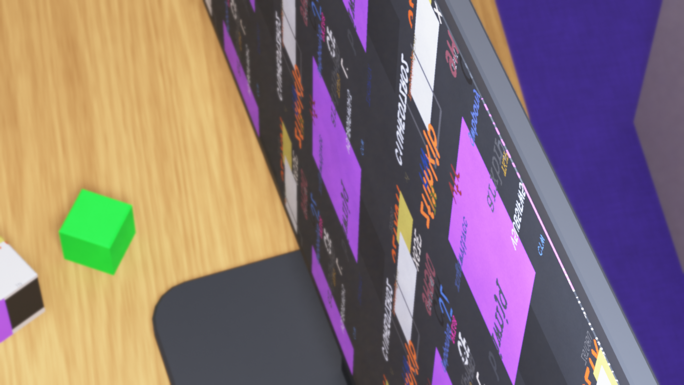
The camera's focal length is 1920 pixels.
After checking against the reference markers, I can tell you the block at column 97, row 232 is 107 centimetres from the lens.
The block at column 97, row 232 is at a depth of 107 centimetres.
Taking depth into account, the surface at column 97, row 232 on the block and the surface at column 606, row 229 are 87 centimetres apart.
